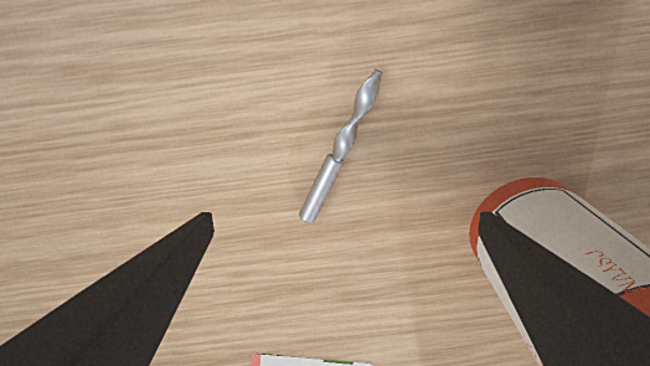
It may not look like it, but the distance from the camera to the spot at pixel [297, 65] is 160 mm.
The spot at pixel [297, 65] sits 160 mm from the camera.
